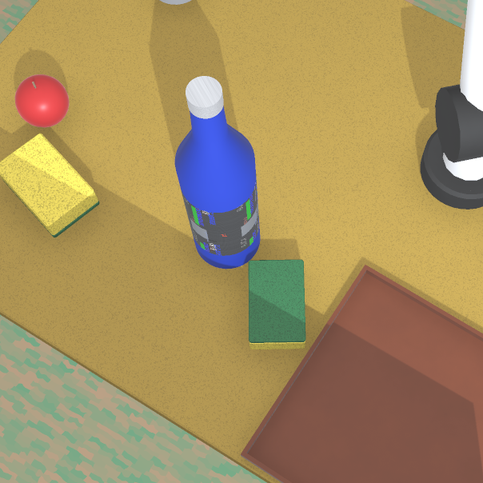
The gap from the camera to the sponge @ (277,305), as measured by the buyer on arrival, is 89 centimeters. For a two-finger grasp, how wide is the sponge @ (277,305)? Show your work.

Depth ≈ 89.0 cm (from the question)
Edge pixels: (249, 304), (304, 304)
Size in the image = 304 - 249 = 55 px
Focal length ≈ 820 px
True size = depth * size in the image / focal length = 89.0 * 55 / 820 = 6.0 cm
